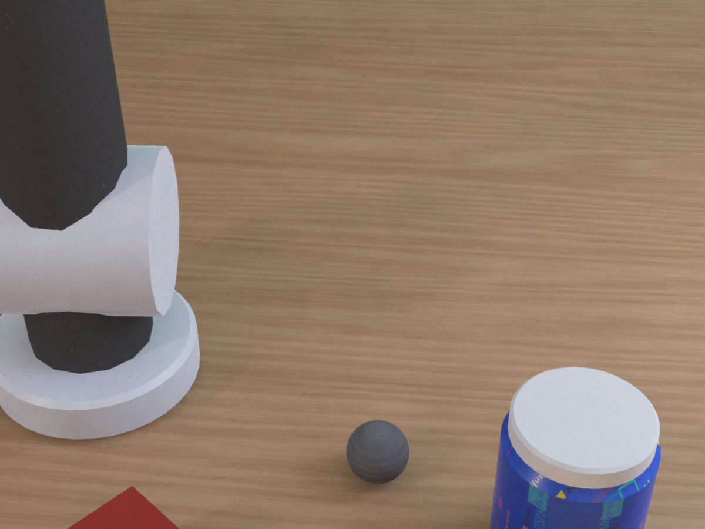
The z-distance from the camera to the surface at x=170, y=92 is 112.9 cm.
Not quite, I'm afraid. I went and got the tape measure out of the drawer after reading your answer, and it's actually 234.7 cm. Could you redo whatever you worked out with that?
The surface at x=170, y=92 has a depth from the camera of 234.7 cm.
